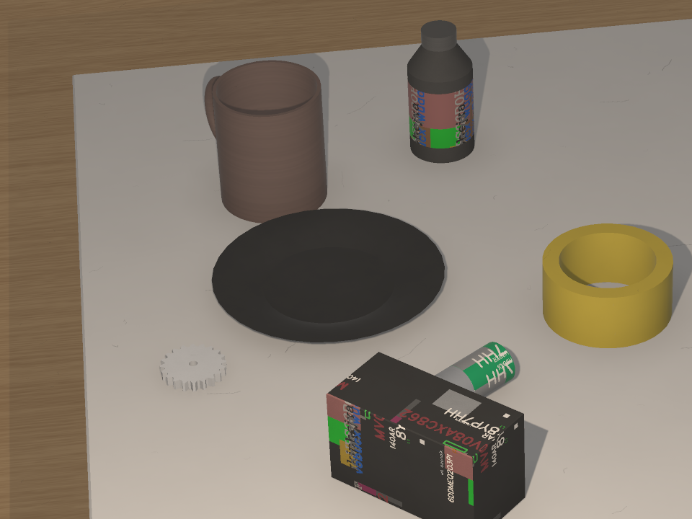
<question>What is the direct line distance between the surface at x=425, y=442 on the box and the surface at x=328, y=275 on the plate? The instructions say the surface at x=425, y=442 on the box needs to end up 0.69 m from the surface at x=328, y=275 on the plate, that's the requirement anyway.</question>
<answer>Estimated: 0.32 m.</answer>
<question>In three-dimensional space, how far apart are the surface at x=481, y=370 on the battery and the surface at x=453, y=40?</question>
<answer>My estimate is 0.36 m.</answer>
